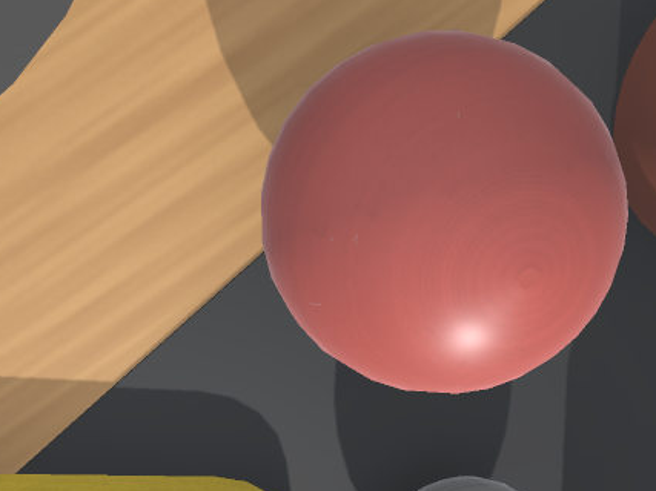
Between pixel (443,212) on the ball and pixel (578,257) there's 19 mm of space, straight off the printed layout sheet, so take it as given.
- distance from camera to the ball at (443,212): 106 mm.
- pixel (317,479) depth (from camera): 175 mm.
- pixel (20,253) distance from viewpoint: 142 mm.
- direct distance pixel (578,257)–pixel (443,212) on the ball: 19 mm.
